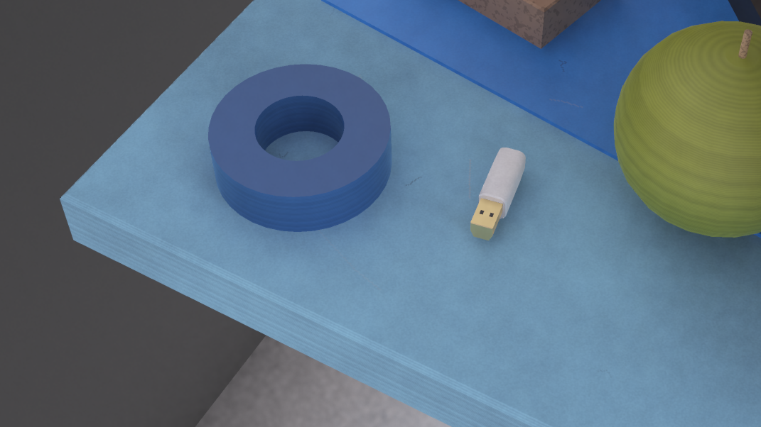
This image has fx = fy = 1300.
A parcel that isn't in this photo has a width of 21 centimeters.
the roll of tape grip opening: 6.3 centimeters
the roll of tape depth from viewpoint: 44.5 centimeters
